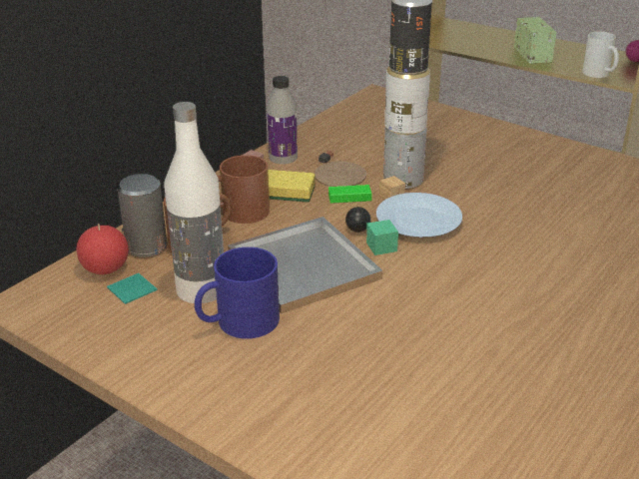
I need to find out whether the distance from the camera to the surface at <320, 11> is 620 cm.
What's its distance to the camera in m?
Relative to the camera, the surface at <320, 11> sits at a depth of 4.74 m.
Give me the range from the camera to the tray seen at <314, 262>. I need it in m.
The z-distance from the camera to the tray seen at <314, 262> is 1.41 m.
